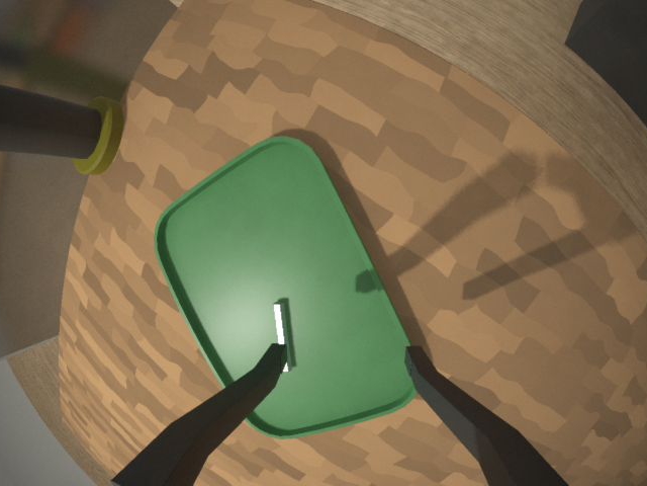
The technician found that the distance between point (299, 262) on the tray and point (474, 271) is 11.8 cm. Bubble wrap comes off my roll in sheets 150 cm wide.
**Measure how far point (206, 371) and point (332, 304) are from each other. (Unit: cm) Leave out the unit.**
13.6

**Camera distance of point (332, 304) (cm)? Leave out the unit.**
19.6

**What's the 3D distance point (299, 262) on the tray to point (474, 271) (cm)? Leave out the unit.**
11.8

